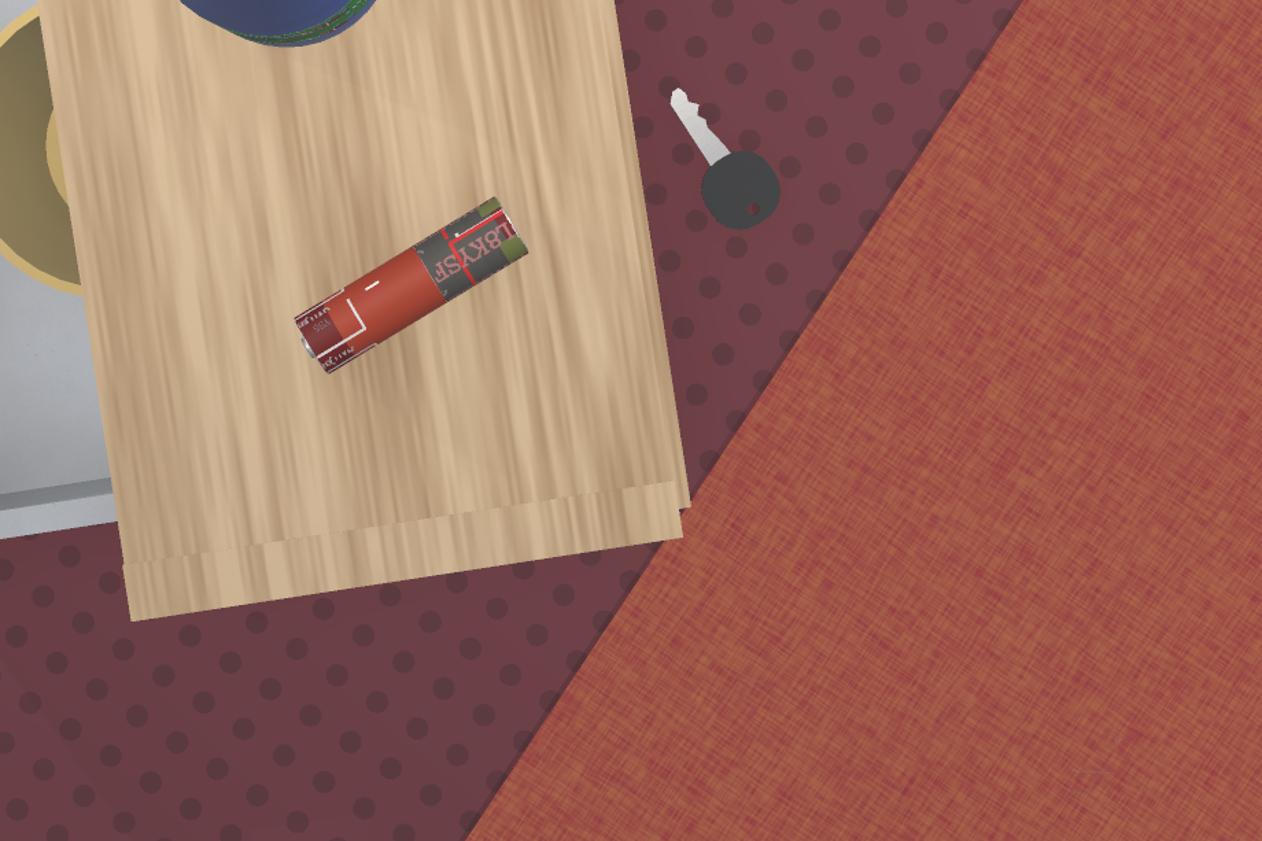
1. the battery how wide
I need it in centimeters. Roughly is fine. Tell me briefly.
Probably around 2 cm.
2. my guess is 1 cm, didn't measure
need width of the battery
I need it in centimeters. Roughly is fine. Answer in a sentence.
I'd estimate 2 cm.
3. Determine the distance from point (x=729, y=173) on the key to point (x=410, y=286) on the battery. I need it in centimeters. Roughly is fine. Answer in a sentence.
I'd say 36 cm.
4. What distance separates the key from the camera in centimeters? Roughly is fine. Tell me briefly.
Maybe 184 cm.
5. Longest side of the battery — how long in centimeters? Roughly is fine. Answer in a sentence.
It's about 7 cm long.
